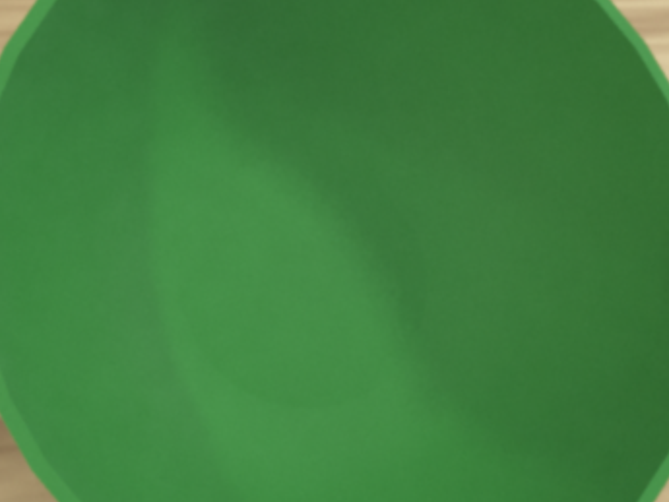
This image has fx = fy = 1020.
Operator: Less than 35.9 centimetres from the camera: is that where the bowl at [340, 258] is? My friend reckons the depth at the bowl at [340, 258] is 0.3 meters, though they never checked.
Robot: Yes
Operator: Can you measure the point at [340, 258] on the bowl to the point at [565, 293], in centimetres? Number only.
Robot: 5.4
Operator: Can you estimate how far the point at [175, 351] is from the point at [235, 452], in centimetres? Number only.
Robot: 2.7
